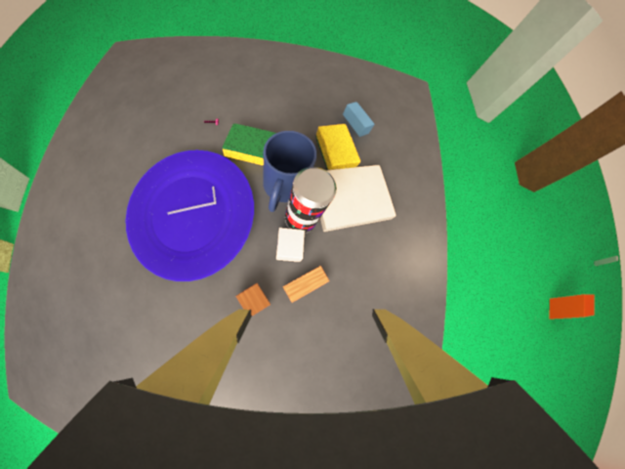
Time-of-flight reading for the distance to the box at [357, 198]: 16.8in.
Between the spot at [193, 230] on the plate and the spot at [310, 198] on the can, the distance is 8.2in.
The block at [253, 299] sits 13.5in from the camera.
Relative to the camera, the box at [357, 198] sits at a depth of 16.8in.
